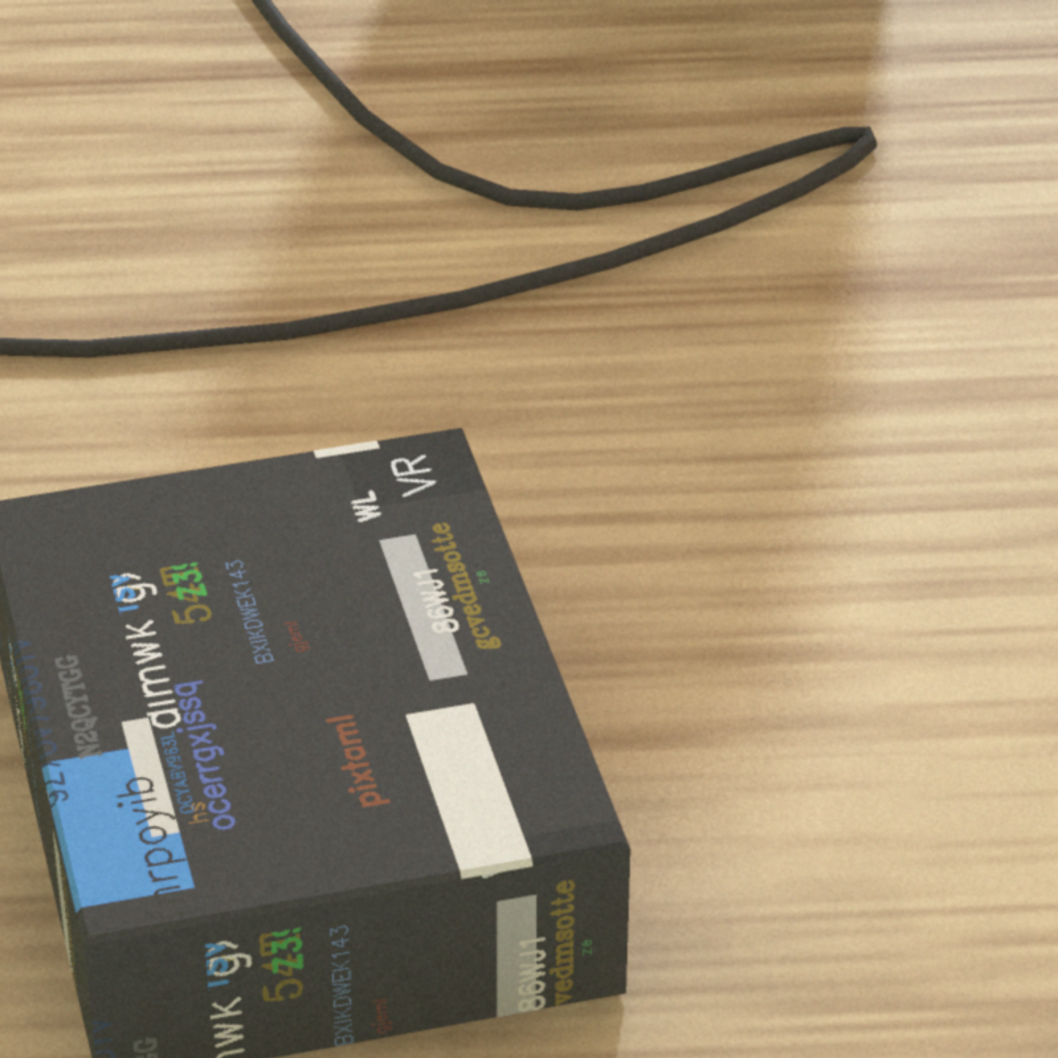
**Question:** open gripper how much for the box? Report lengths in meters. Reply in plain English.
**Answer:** The physical width of the box comes out to 0.076 metres.

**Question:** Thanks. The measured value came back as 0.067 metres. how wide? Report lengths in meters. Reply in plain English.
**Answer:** For the box, the width is 0.067 metres.

